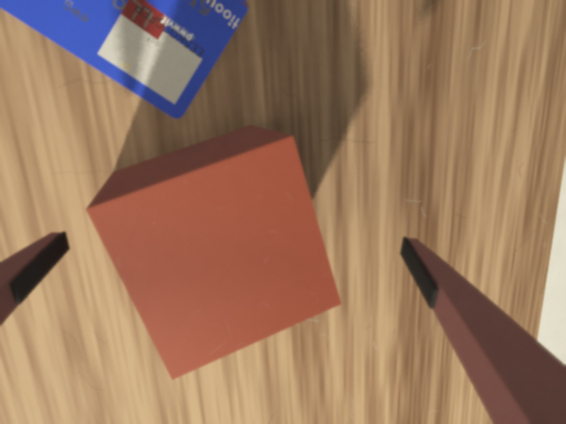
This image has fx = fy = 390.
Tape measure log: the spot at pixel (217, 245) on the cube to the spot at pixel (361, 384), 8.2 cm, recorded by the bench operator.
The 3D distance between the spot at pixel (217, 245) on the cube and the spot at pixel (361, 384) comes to 8.2 cm.
